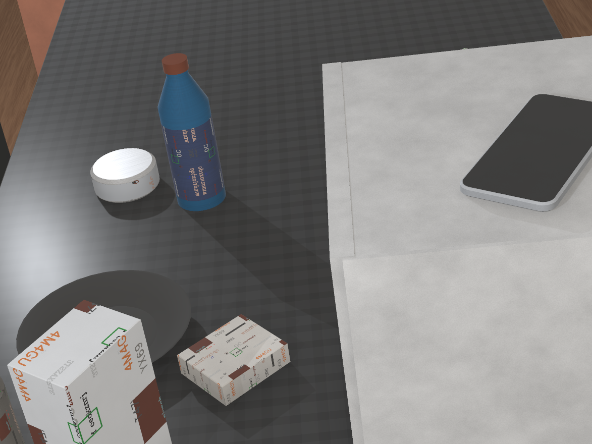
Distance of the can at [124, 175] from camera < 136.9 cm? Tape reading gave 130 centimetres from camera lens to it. Yes
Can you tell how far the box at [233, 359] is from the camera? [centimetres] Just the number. 102.2
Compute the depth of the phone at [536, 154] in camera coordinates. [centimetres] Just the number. 77.2
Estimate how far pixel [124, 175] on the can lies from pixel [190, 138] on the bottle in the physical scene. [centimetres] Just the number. 11.6
